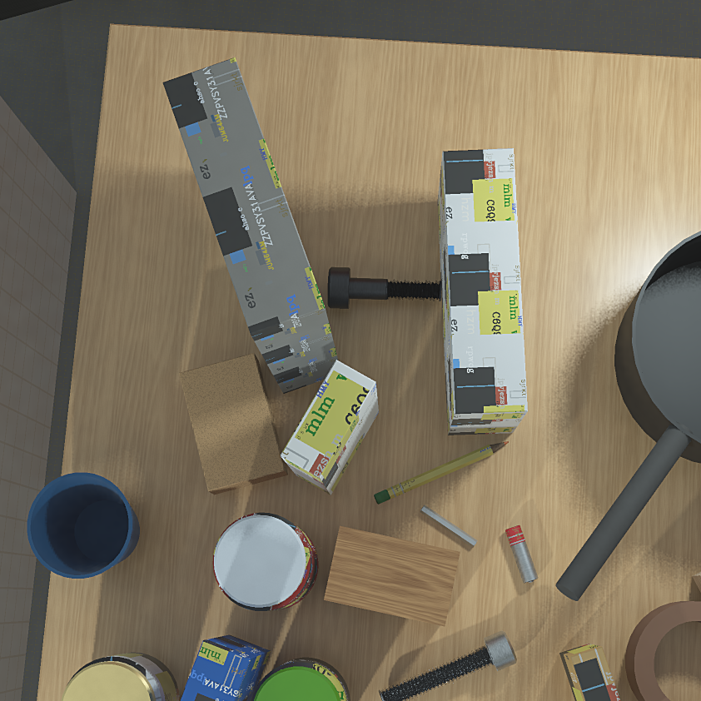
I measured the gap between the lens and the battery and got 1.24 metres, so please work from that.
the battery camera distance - 1.24 metres
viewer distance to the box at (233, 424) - 1.24 metres
